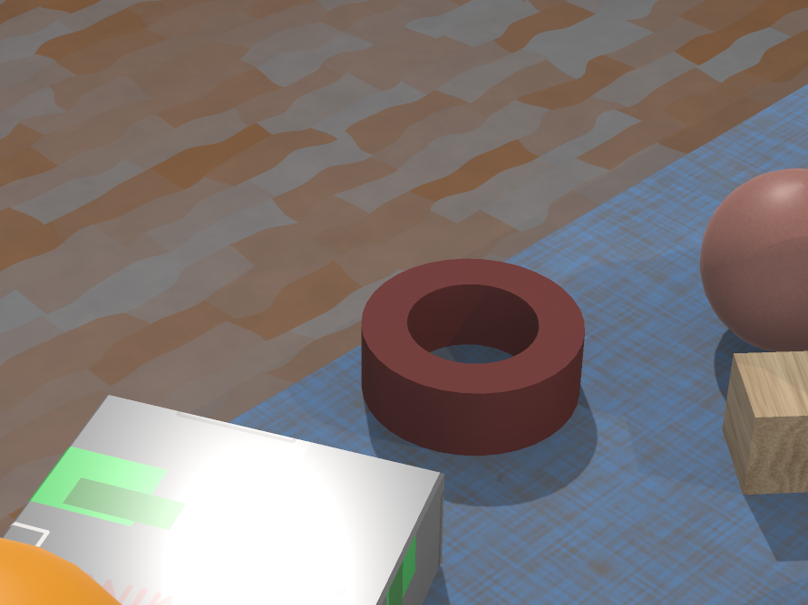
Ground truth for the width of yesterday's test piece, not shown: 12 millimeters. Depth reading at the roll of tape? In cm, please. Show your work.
Actual size ≈ 5.3 cm
Edges: (361, 357), (582, 357)
Size in the image = 582 - 361 = 221 px
Focal length ≈ 1870 px
Distance from the camera = focal length × actual size / size in the image = 1870 × 5.3 / 221 = 44.8 cm
